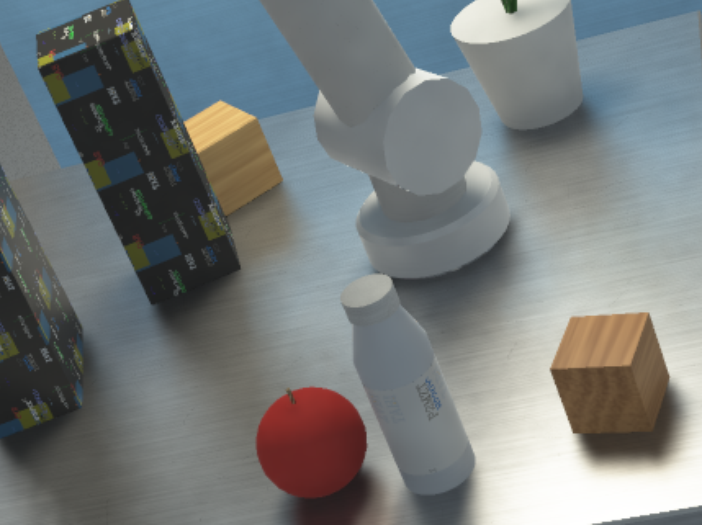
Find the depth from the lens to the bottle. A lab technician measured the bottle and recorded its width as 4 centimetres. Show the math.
True size = 4.0 cm, as given
Edge pixels: (368, 399), (439, 369)
Size in pixels = sqrt((439 - 368)**2 + (399 - 369)**2) = 77 px
Focal length ~ 1740 px
Distance from the camera = focal length * true size / size in pixels = 1740 * 4.0 / 77 = 90.4 cm
